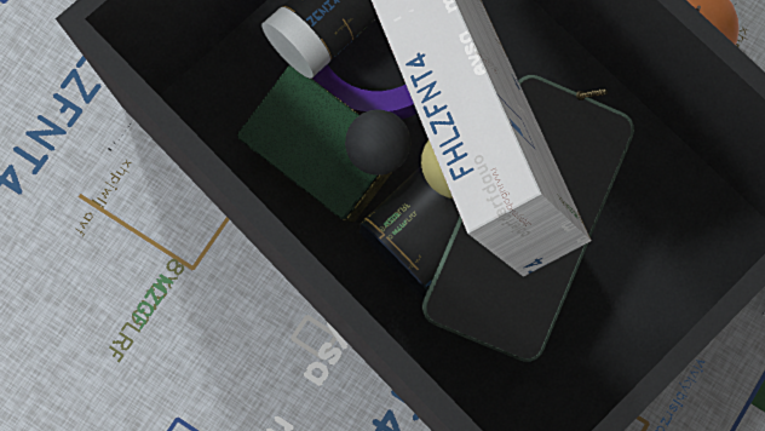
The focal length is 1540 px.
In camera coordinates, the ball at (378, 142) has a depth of 91.4 cm.
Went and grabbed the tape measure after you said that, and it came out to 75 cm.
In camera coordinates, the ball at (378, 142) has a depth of 75 cm.
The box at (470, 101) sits 64.4 cm from the camera.
